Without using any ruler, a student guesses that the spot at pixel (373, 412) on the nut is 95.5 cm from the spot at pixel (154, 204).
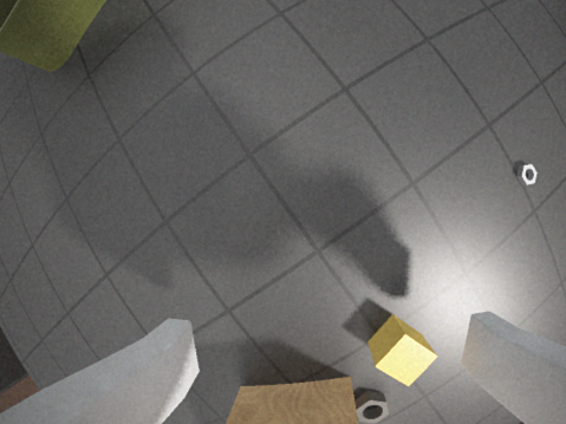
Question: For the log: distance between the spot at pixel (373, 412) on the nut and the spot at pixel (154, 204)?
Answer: It's about 15.7 cm.

